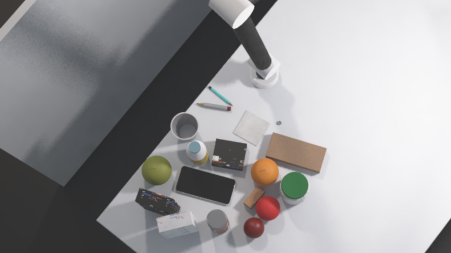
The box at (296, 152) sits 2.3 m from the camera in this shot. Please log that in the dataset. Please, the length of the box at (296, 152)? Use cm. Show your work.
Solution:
Distance ~ 230.0 cm (your figure)
Opposite edges: (269, 144), (322, 160)
Size in the image = sqrt((322 - 269)**2 + (160 - 144)**2) = 55 px
Focal length ~ 840 px
Real size = distance * size in the image / focal length = 230.0 * 55 / 840 = 15.1 cm
